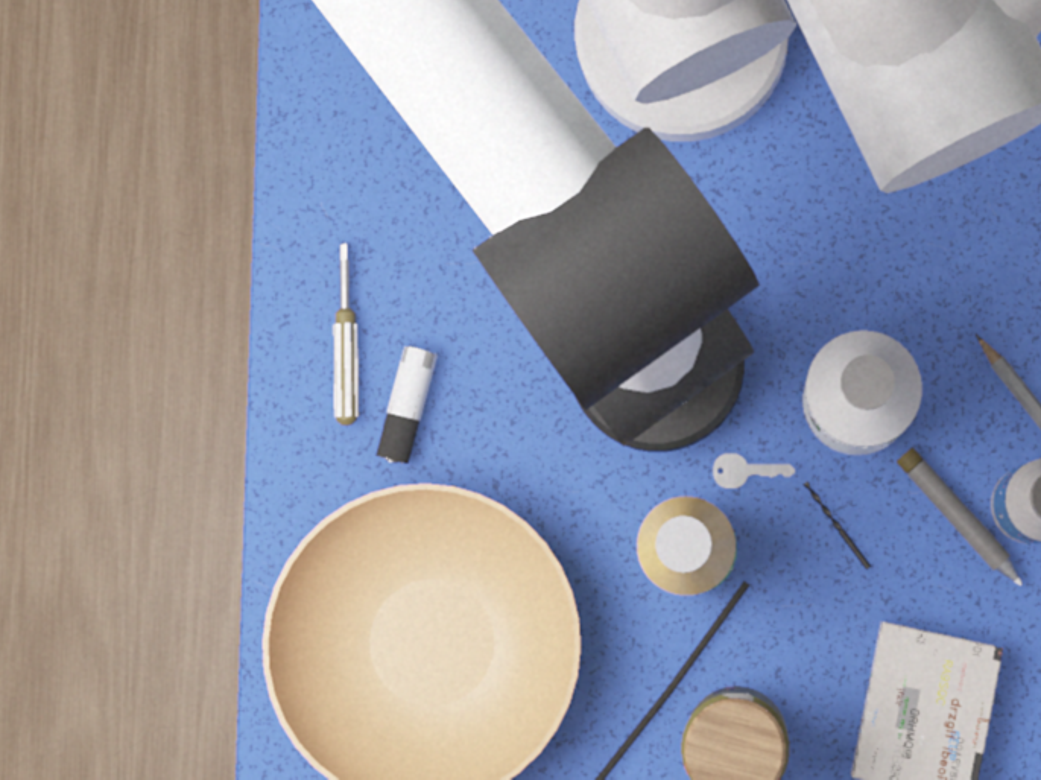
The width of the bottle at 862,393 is 0.07m.
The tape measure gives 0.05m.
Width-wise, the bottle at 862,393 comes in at 0.05m.
